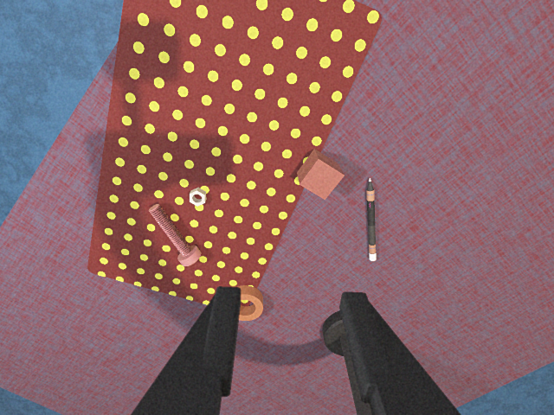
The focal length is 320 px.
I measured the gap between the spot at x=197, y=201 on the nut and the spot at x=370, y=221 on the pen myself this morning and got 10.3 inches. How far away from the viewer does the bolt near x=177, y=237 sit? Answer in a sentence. That's 19.1 inches.
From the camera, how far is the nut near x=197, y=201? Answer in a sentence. That's 18.8 inches.
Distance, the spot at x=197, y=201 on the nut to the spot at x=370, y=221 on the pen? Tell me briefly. Using the given value, 10.3 inches.
